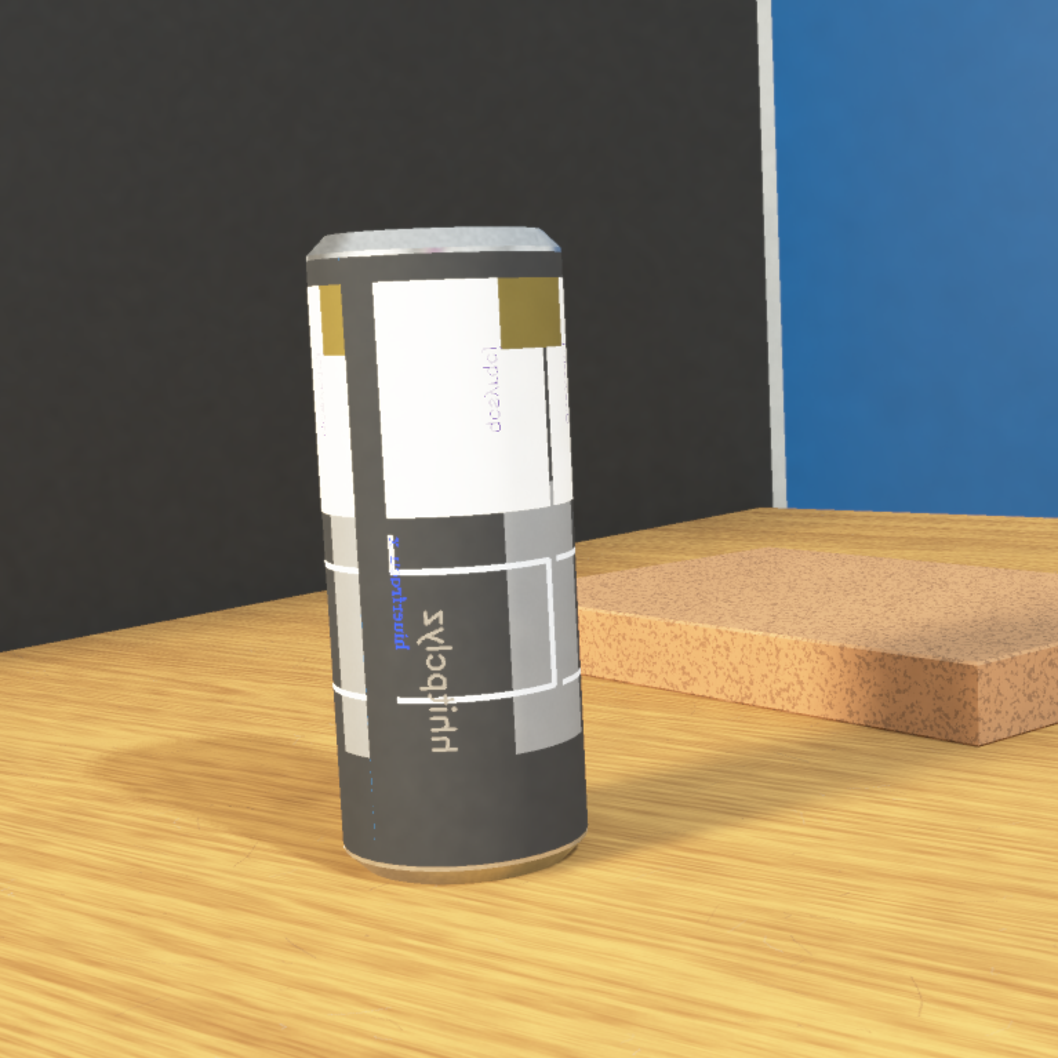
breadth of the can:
0.051m
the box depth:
0.52m
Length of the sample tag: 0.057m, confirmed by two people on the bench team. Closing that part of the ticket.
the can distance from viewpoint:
0.373m
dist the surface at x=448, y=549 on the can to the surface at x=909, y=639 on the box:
0.186m
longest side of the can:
0.133m
